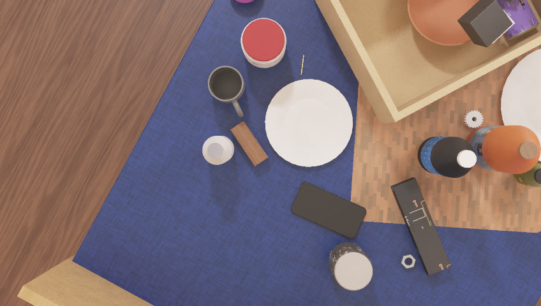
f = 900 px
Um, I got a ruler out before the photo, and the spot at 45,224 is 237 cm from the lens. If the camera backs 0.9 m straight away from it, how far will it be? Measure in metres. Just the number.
3.27
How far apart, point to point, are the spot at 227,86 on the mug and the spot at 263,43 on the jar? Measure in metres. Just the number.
0.15
